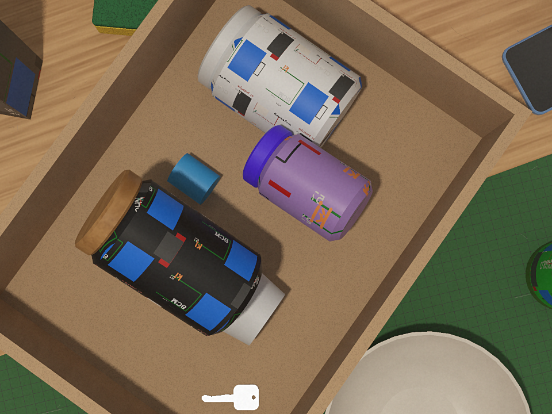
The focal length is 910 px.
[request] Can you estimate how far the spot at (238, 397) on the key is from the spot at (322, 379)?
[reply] 9.6 centimeters
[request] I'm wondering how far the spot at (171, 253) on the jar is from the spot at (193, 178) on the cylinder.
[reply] 15.3 centimeters
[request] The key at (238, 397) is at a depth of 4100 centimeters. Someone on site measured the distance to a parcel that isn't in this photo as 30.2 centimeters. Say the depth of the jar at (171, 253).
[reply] 67.5 centimeters
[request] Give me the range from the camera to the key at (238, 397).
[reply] I think there's been a mix-up: it looks like 82.8 centimeters, not 4100 centimeters.
